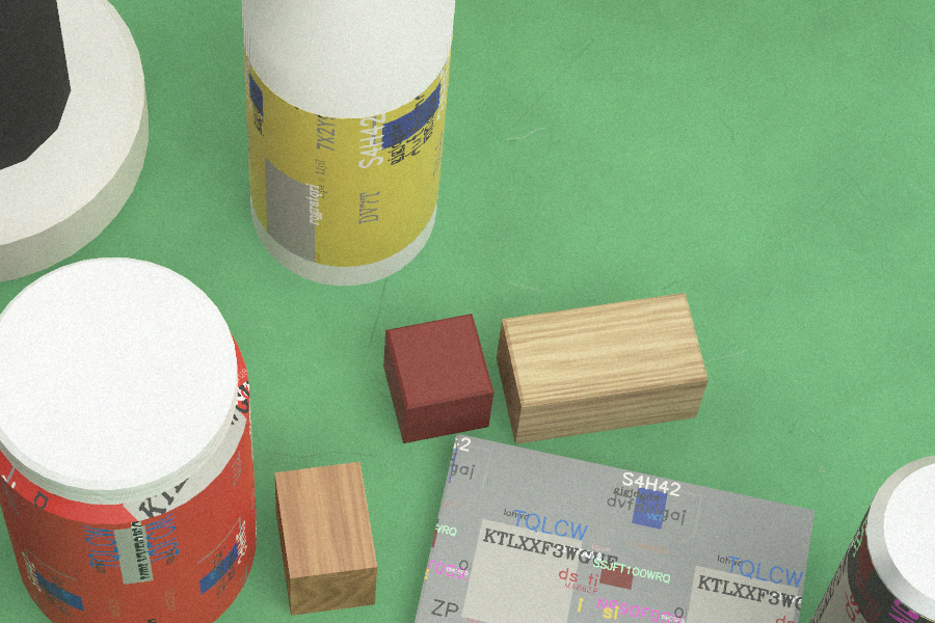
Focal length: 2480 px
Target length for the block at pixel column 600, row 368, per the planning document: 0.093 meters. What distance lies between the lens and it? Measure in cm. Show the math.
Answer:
Real size ≈ 6.8 cm
Opposite edges: (502, 382), (700, 353)
Size in pixels = √((700 - 502)² + (382 - 353)²) = 200 px
Depth = focal length · real size / size in pixels = 2480 · 6.8 / 200 = 84.3 cm
